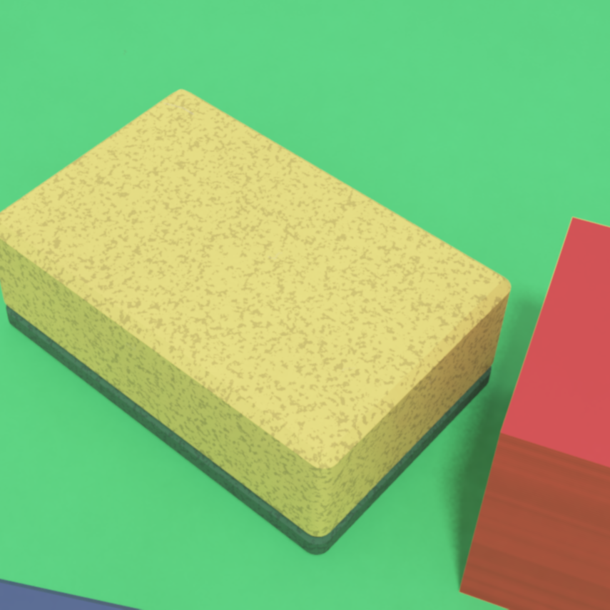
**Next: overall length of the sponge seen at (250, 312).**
98 mm.

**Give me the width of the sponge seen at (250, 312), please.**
67 mm.

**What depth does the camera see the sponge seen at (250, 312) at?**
247 mm.

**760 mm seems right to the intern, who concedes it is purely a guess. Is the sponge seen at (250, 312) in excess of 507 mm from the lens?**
No.

